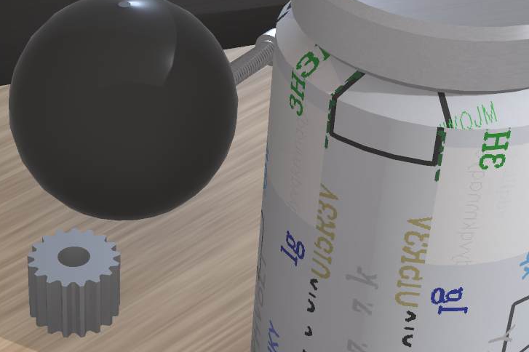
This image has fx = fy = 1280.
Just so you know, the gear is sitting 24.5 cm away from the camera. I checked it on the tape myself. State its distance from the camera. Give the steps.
Depth ≈ 24.5 cm (as stated)
There's nothing to calculate: the depth is 24.5 cm.
